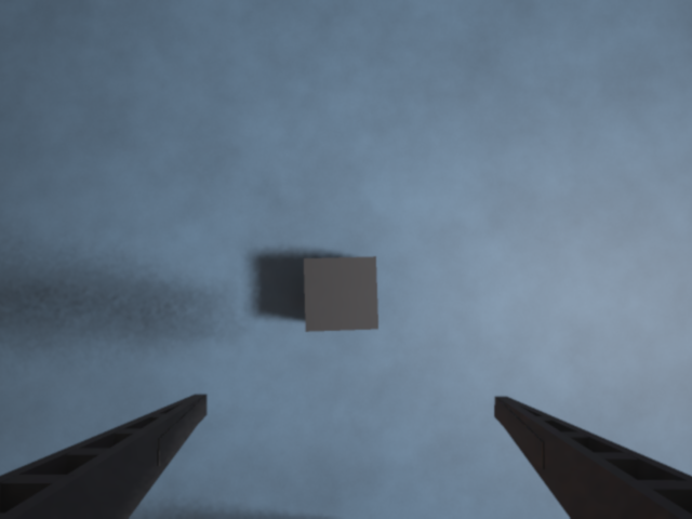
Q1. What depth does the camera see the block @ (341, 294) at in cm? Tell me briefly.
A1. Approximately 22.9 cm.

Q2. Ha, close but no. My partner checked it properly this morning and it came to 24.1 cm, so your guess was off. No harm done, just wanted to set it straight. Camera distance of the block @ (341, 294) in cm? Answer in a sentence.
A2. That's 24.1 cm.

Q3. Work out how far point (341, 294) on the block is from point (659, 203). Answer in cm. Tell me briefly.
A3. 25.5 cm

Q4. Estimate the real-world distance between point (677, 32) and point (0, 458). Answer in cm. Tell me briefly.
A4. Straight line: 59.9 cm.

